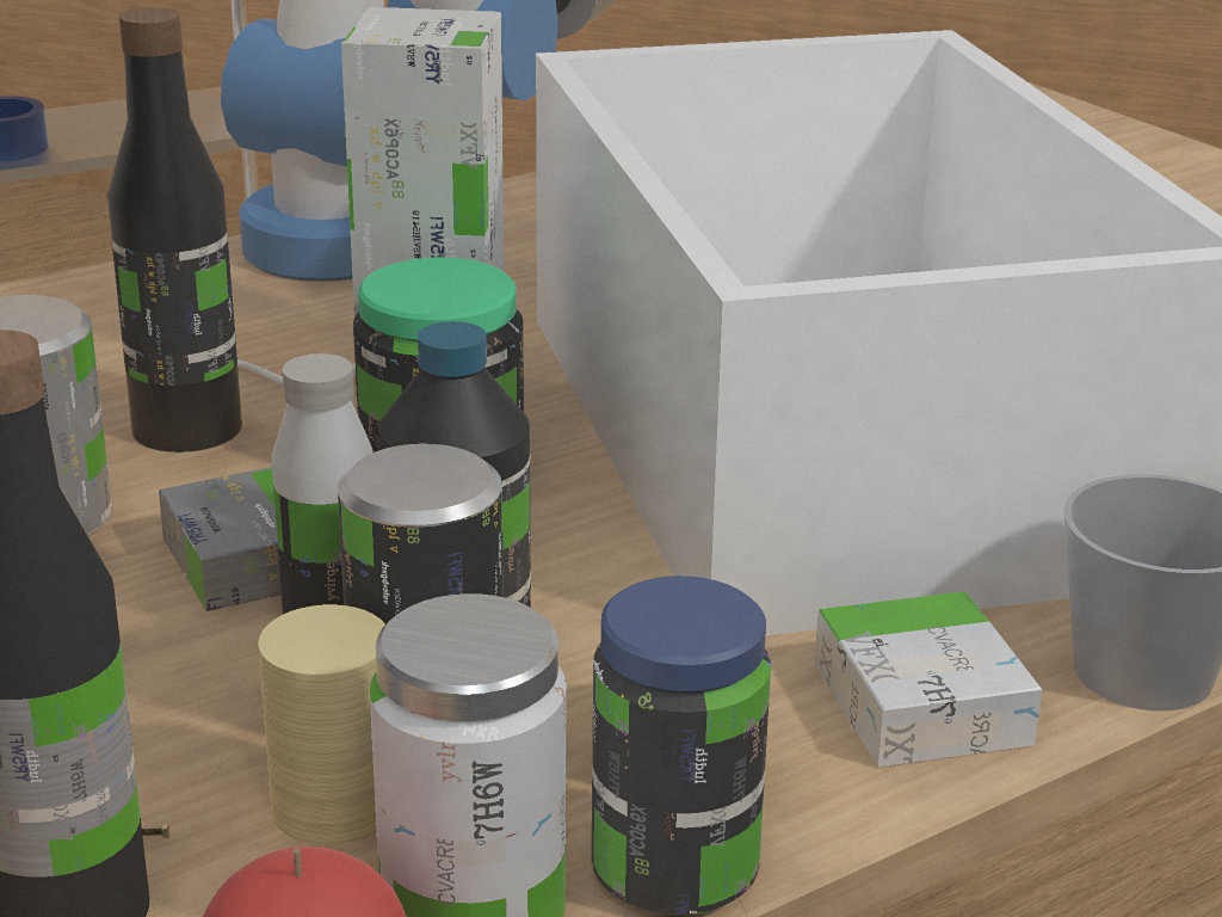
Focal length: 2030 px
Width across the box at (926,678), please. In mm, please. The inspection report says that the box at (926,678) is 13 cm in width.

130 mm

